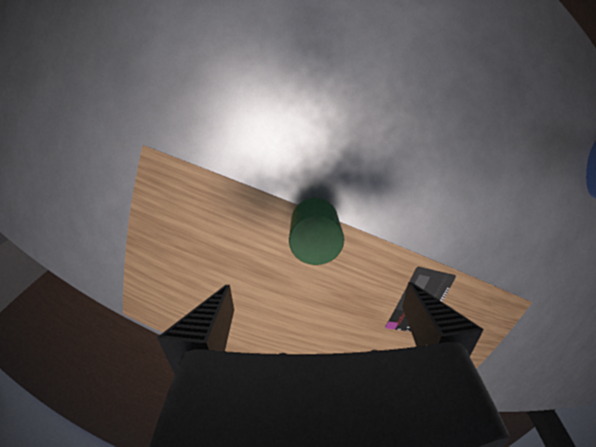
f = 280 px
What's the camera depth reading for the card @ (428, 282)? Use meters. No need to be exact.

Roughly 0.28 meters.

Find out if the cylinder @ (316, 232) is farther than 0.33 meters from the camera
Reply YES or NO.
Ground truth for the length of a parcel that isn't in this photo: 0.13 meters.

NO.

